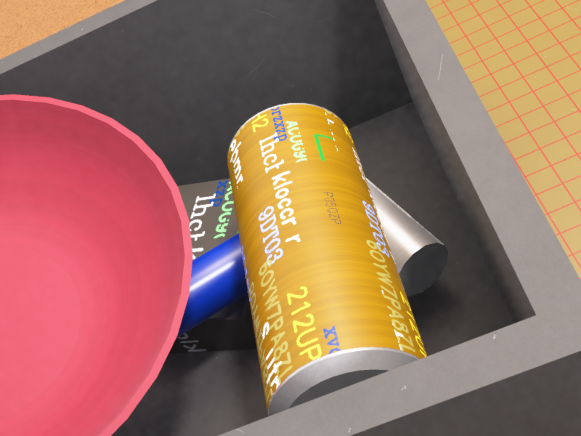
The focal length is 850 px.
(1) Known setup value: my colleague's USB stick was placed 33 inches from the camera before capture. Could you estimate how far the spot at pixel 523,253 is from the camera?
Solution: 8.9 inches
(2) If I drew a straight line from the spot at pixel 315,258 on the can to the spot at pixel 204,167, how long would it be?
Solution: 8 inches
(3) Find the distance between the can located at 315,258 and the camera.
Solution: 10.8 inches
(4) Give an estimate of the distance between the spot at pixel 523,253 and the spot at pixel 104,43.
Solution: 9.8 inches
